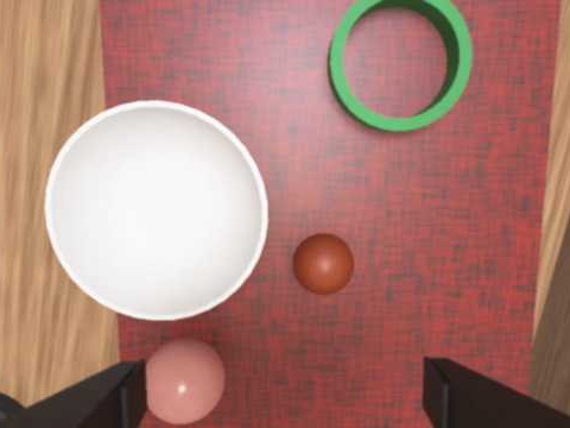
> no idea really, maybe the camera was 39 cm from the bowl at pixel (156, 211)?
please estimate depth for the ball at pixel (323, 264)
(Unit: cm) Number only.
30.2
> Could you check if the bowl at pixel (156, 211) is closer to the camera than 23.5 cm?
no
